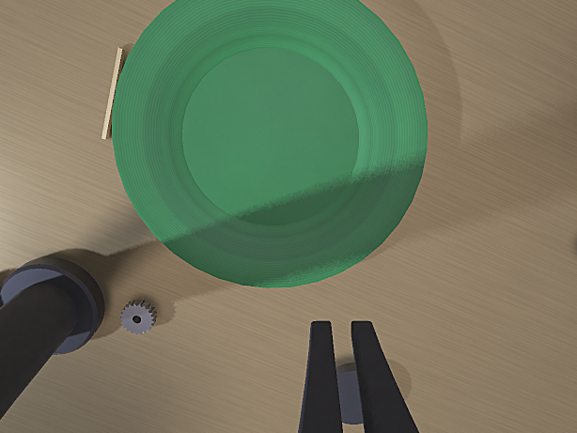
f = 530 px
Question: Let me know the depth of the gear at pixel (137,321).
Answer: Estimated at 490 millimetres.

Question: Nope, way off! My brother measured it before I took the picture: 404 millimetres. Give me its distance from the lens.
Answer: Using the given value, 404 millimetres.

